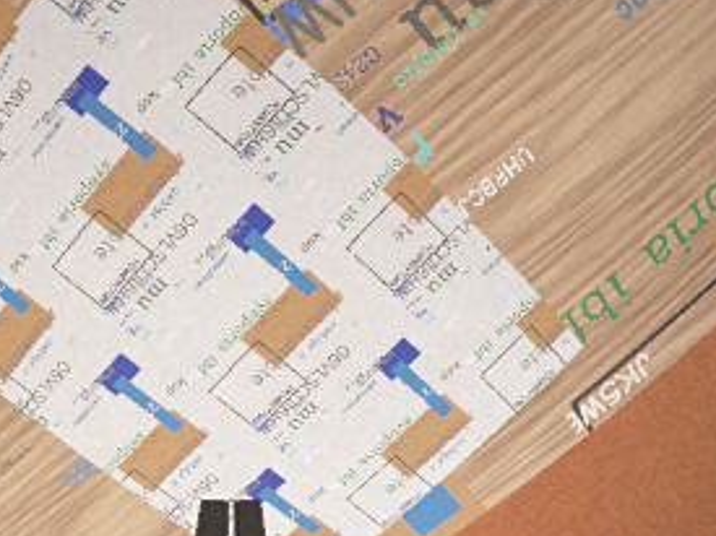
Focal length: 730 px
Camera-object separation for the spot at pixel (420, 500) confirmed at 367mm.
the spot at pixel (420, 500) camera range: 367mm
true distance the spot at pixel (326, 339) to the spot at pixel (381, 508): 101mm
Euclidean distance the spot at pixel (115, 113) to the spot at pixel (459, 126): 147mm
